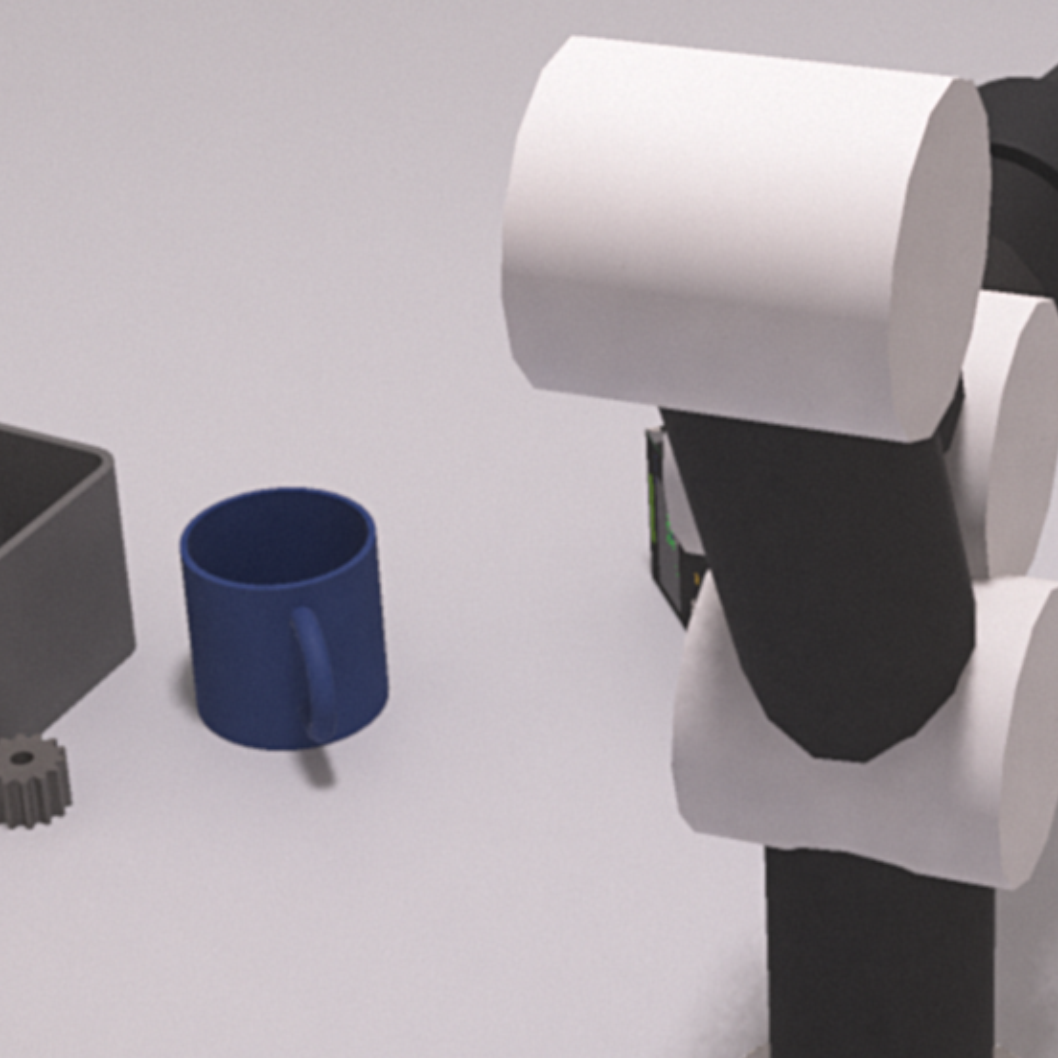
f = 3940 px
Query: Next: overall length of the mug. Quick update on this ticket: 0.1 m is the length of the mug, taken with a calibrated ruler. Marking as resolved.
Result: 0.1 m
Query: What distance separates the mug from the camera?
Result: 1.42 m
